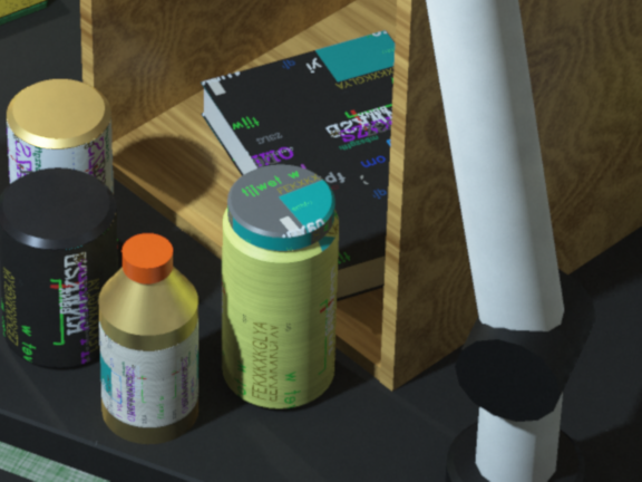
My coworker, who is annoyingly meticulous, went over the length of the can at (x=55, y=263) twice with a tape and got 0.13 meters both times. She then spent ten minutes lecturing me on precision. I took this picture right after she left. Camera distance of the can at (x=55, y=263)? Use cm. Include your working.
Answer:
Physical size ~ 13.0 cm (as stated)
Edges: (55, 167), (61, 367)
Apparent size = sqrt((61 - 55)**2 + (367 - 167)**2) = 200 px
Focal length ~ 3410 px
Distance = focal length * physical size / apparent size = 3410 * 13.0 / 200 = 221.7 cm
